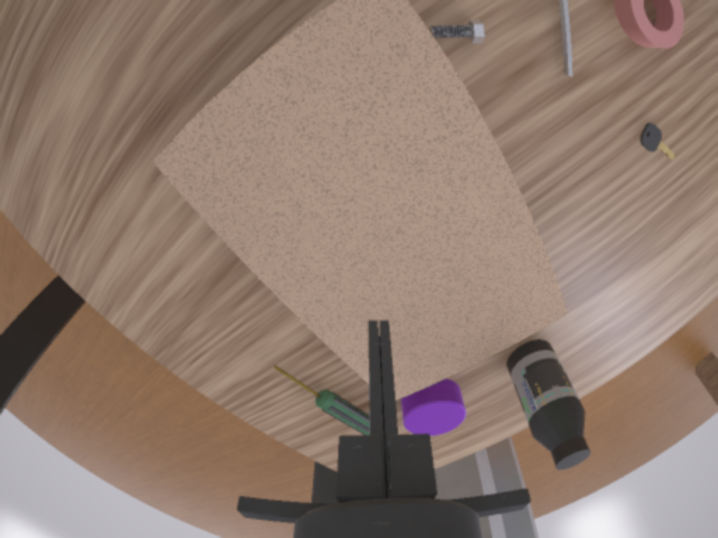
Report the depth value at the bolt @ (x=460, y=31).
6.3in.

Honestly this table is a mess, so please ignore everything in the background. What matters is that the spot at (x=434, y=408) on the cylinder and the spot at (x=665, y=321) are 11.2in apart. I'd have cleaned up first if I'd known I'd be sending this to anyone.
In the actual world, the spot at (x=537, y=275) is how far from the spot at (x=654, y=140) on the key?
5.8in.

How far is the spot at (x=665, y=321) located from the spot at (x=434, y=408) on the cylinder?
11.2in.

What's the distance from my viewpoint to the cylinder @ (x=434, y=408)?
11.5in.

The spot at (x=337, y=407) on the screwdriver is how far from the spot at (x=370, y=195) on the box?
8.3in.

